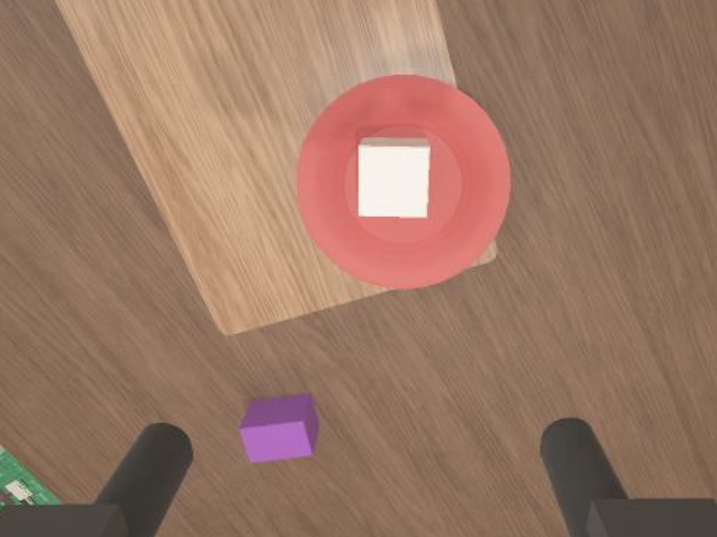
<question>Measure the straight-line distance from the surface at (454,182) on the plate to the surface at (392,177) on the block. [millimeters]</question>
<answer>I get 74 mm.</answer>
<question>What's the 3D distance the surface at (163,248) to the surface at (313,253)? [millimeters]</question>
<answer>They're about 136 mm apart.</answer>
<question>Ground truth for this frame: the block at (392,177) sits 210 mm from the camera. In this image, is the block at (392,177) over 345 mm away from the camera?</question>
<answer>nope</answer>
